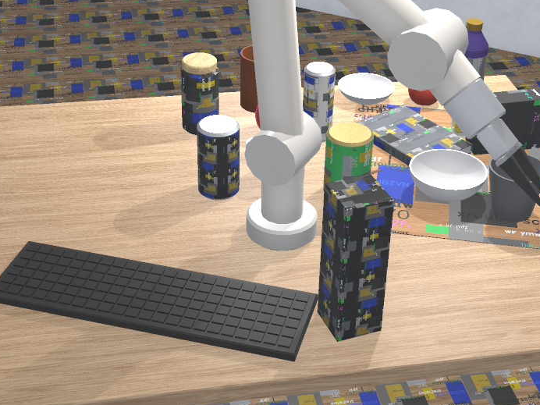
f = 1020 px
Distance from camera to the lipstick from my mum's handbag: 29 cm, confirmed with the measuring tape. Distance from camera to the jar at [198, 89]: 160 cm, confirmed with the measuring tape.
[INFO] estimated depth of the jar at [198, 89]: 160 cm.
